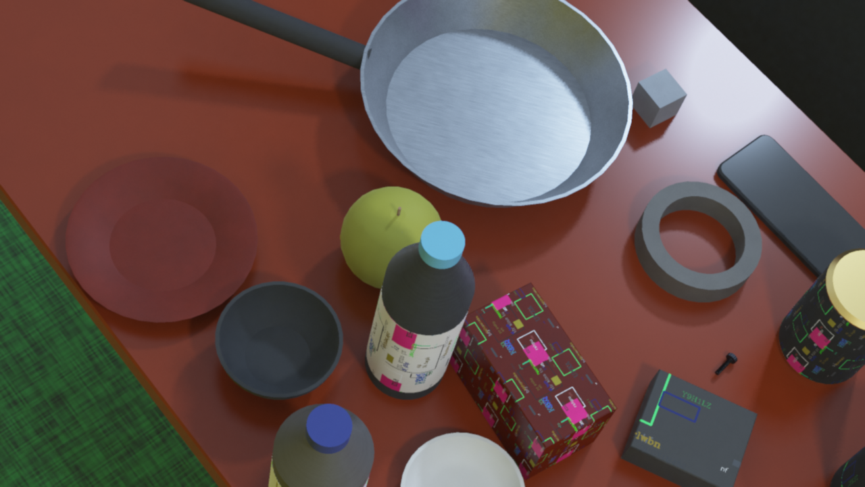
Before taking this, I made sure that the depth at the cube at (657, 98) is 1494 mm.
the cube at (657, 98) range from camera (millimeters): 1494
